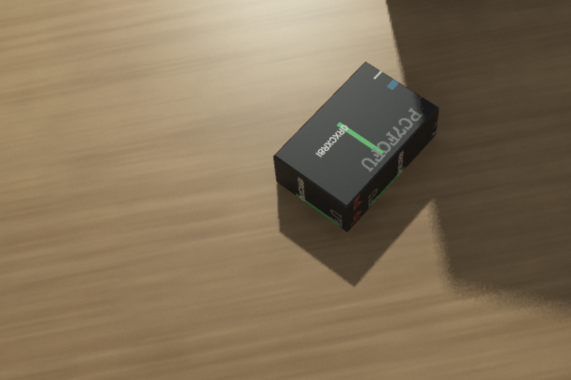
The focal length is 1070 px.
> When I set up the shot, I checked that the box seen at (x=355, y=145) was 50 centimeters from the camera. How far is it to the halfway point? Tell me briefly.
Going by the figure you gave, it's 25 centimeters.
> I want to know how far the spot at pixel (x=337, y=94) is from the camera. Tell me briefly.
Depth: 51.5 centimeters.
